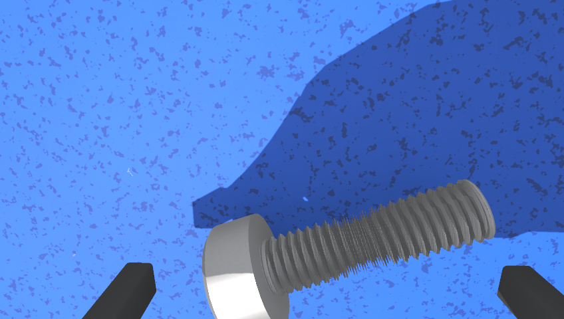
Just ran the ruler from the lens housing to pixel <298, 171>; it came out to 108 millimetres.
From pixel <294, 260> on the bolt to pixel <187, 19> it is 78 millimetres.
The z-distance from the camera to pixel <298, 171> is 108 millimetres.
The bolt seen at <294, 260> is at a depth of 91 millimetres.
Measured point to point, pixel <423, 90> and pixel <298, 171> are 46 millimetres apart.
